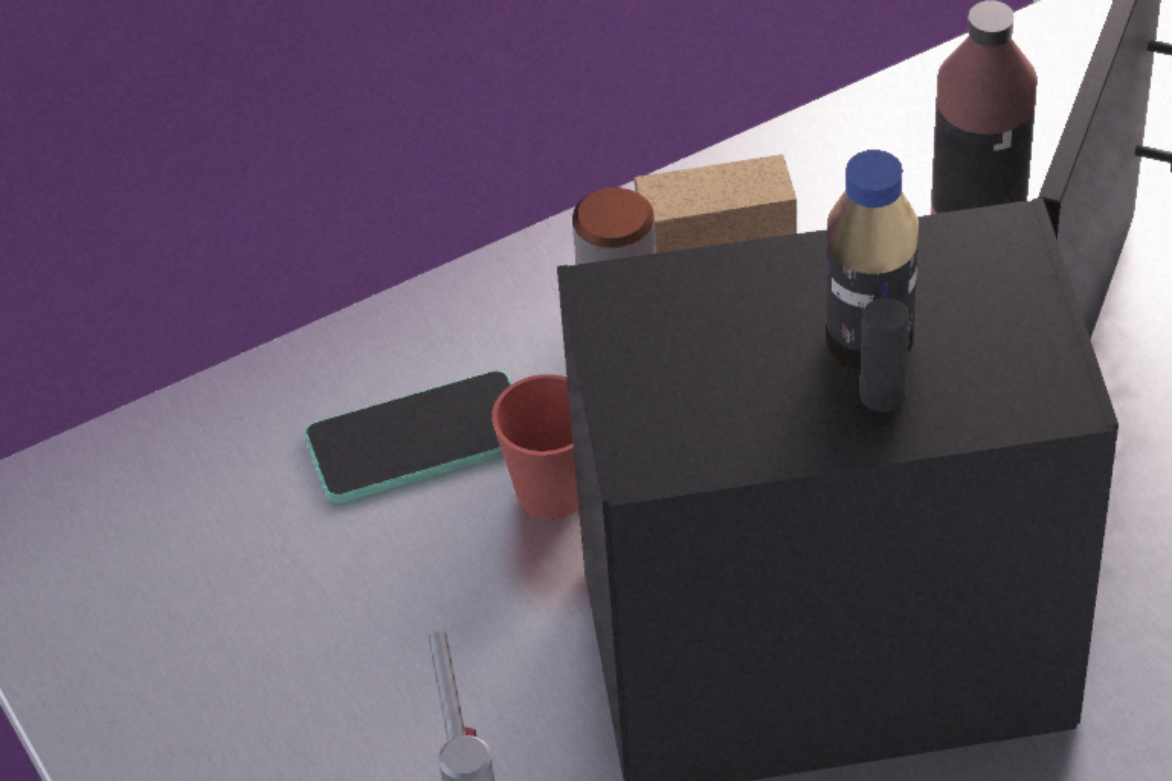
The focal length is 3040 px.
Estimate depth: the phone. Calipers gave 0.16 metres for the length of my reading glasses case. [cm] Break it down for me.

Real size: about 12.1 cm
Endpoints: (314, 466), (490, 415)
Size in the image = sqrt((490 - 314)^2 + (466 - 415)^2) = 183 px
Distance from the camera = focal length * real size / size in the image = 3040 * 12.1 / 183 = 201.0 cm
